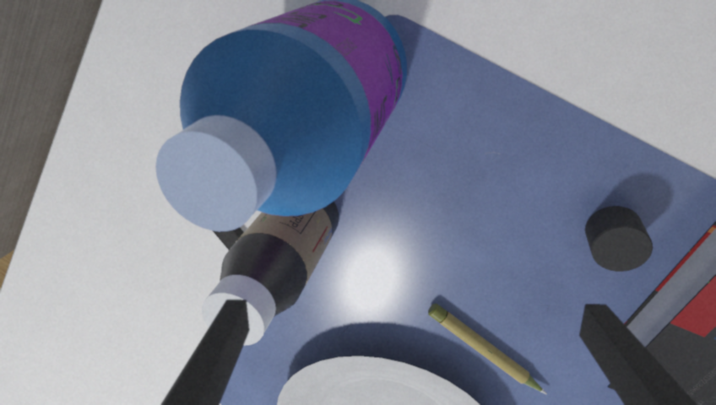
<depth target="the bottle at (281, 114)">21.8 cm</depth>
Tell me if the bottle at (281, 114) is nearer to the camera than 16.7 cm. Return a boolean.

false

